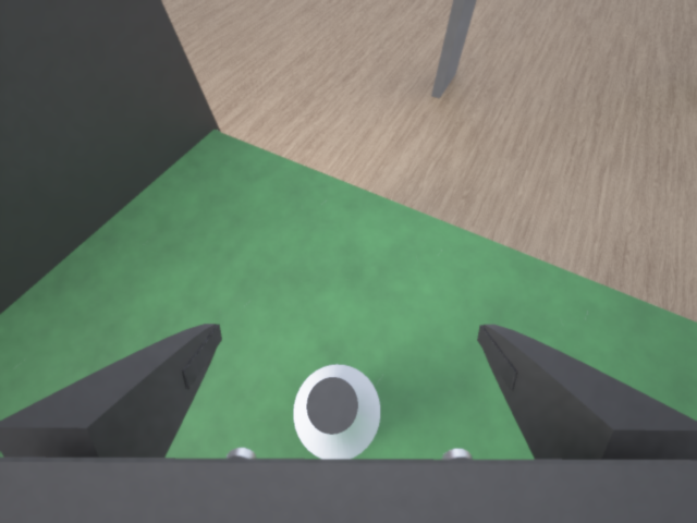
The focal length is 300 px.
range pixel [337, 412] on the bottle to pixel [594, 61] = 251.3cm.
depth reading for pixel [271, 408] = 33cm.
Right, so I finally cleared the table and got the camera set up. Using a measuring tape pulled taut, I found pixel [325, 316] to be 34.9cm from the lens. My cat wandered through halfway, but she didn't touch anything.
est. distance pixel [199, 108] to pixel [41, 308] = 34.9cm.
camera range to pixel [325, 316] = 34.9cm.
